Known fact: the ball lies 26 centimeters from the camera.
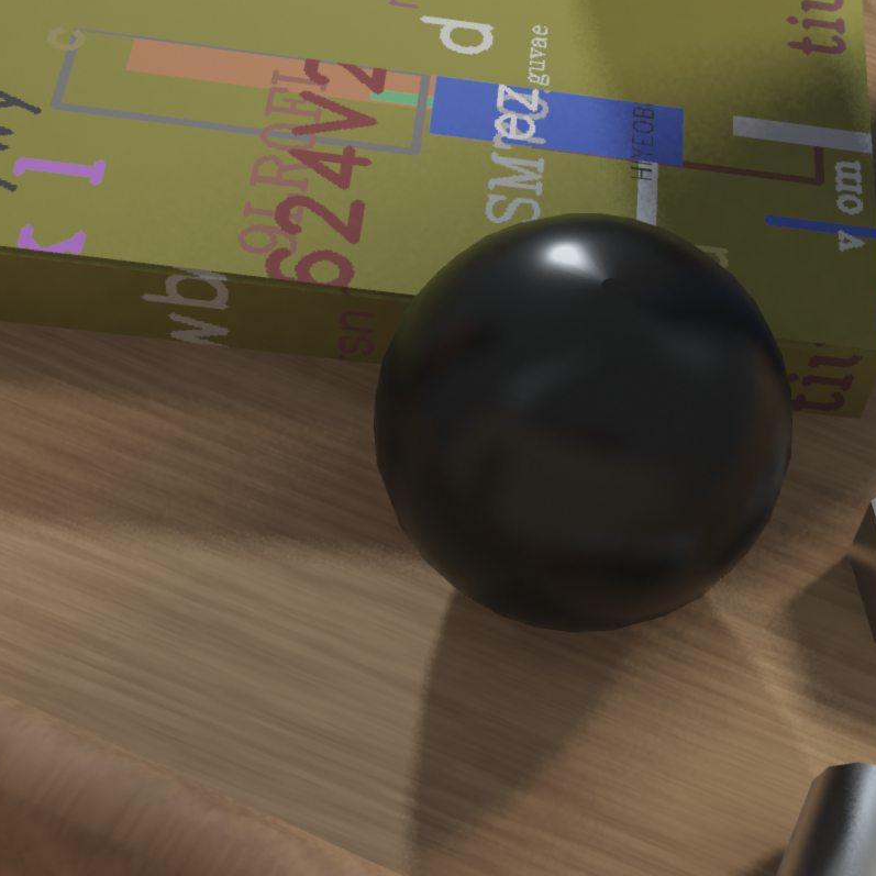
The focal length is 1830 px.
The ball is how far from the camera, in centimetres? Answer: 26 centimeters
